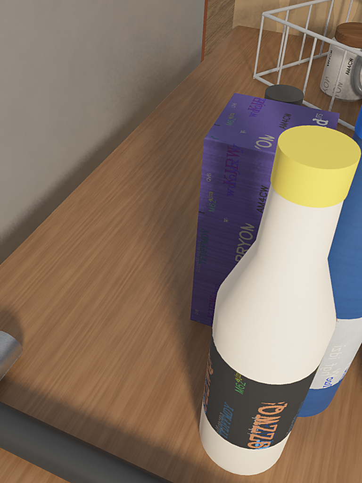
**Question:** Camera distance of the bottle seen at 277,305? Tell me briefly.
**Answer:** 0.2m from the camera.

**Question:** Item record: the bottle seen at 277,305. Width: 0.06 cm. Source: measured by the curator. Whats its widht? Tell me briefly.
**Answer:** That 0.06 cm doesn't fit this picture. I'd estimate 0.06m.

